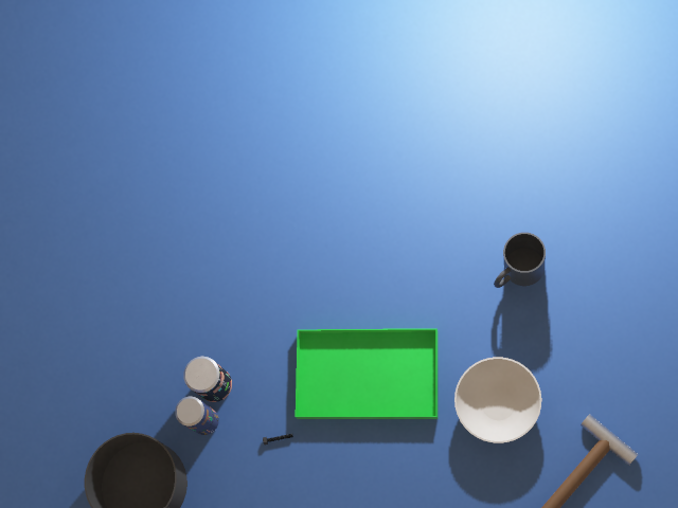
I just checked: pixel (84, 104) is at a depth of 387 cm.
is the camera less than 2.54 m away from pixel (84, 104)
no
